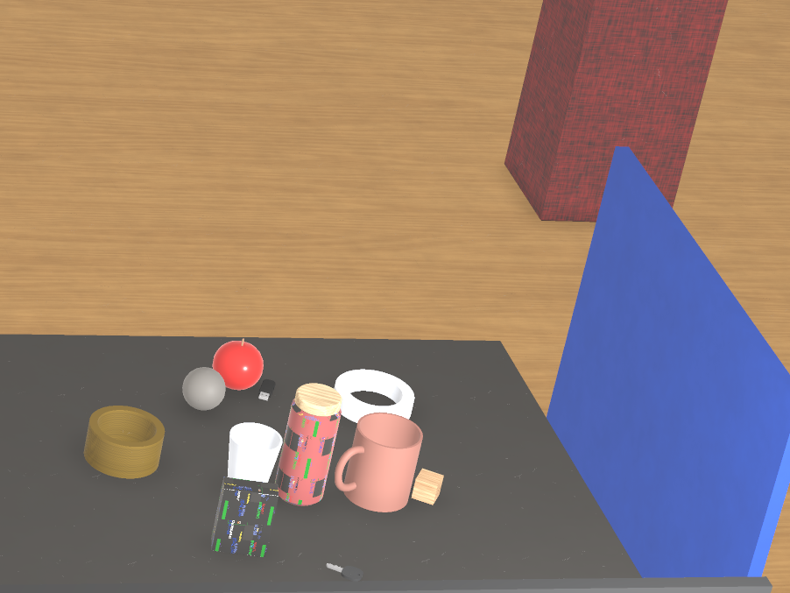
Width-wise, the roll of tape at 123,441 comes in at 0.1 metres.
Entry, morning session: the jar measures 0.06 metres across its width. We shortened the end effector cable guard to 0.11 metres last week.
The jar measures 0.06 metres across.
